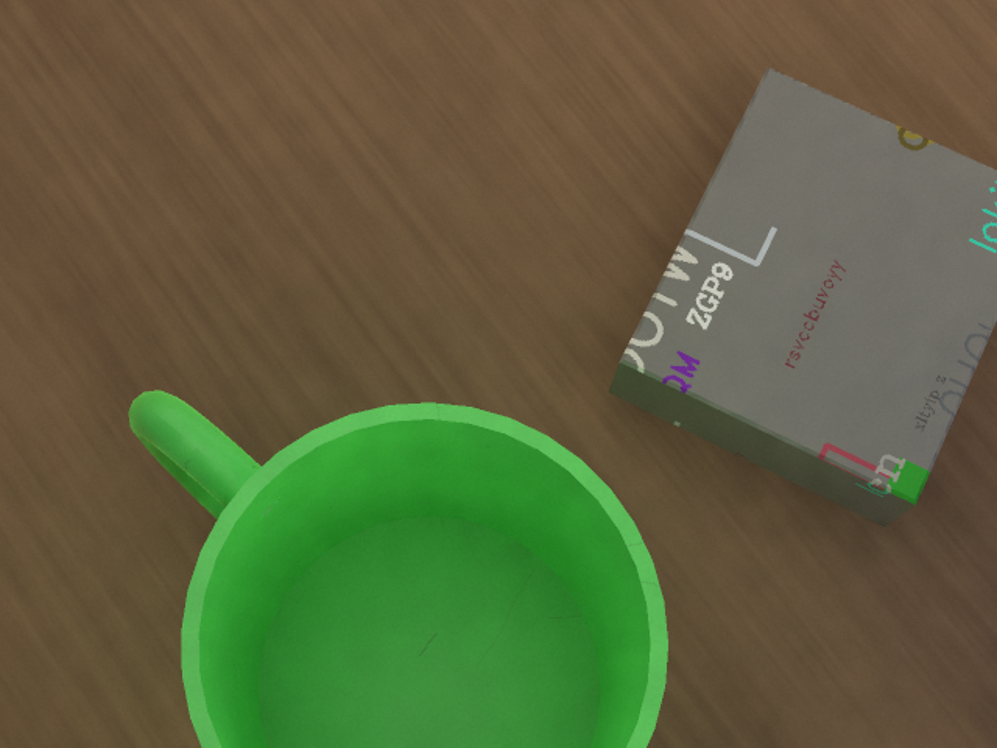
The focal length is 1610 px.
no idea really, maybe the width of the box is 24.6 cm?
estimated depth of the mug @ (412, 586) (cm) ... 36.5
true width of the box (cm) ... 7
